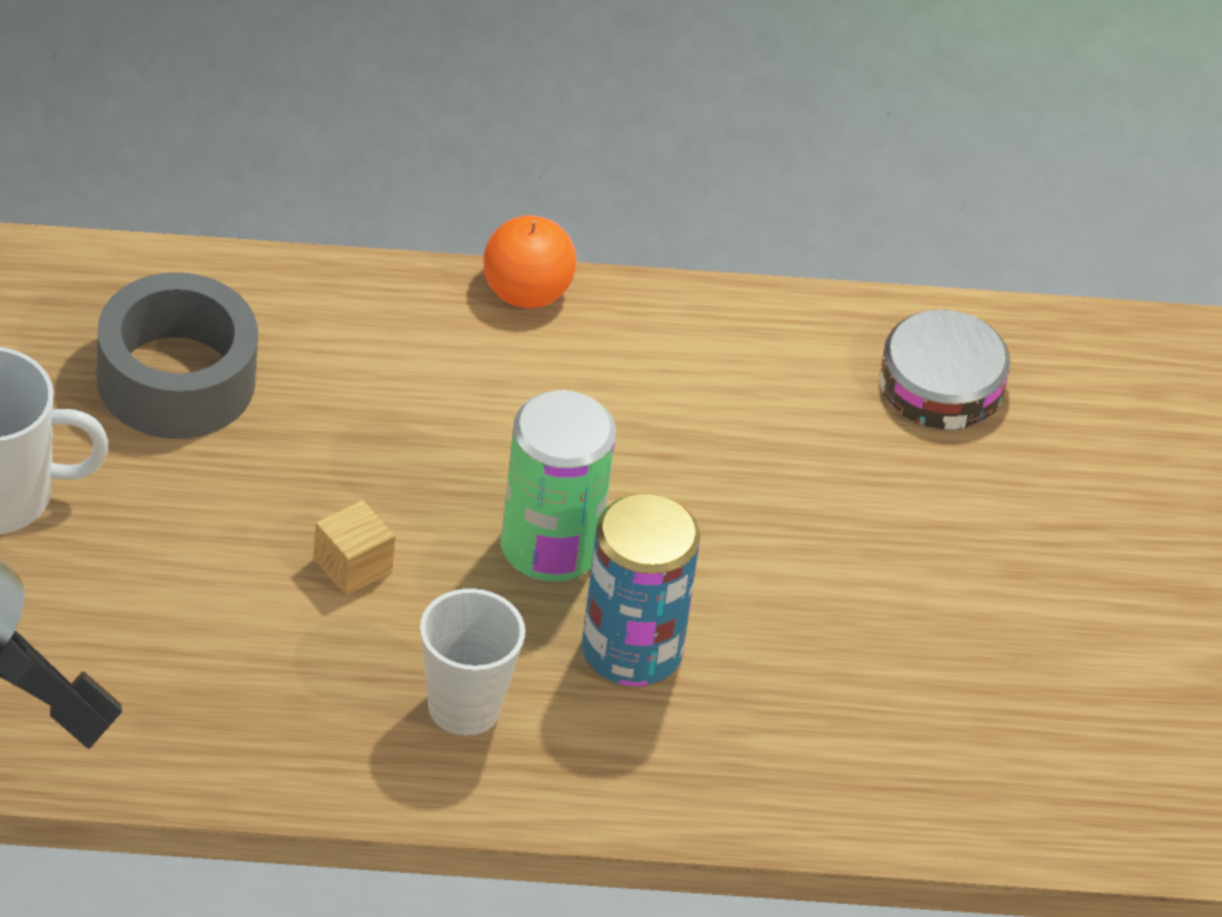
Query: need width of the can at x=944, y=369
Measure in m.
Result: The width across the can at x=944, y=369 works out to 0.08 m.
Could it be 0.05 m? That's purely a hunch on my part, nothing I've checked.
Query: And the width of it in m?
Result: Measured across, the can at x=944, y=369 comes to 0.08 m.
